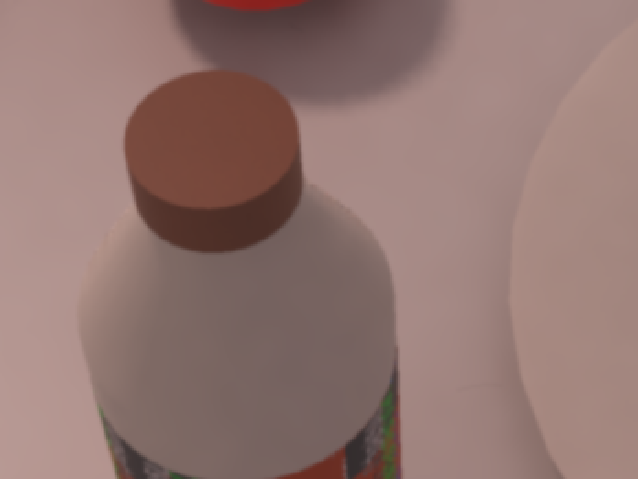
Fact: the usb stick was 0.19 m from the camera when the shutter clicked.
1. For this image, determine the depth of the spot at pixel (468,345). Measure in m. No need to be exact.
0.53 m
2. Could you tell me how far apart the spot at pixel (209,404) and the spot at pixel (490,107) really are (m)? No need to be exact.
0.21 m
